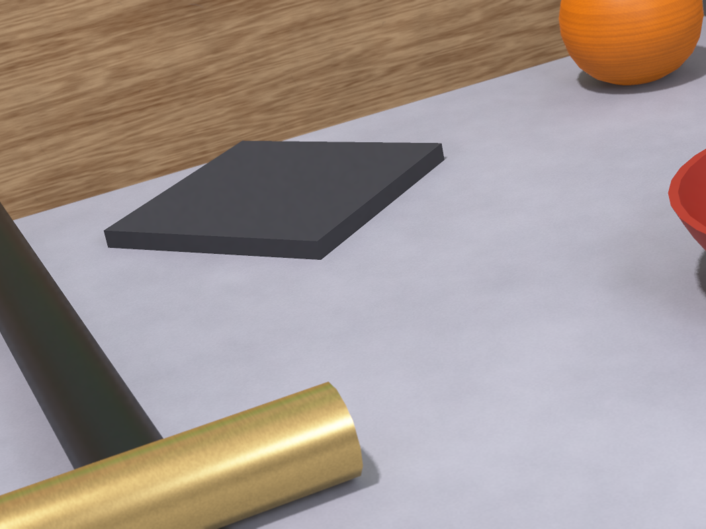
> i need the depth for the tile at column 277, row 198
24.4 inches.
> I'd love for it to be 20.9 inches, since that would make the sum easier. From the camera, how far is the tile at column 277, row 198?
24.4 inches.
